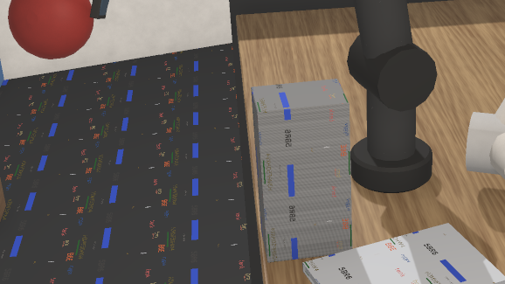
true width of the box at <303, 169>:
97 mm
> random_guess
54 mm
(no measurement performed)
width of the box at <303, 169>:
97 mm
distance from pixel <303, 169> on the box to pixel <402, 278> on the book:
150 mm
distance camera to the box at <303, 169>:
972 mm
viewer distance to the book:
962 mm
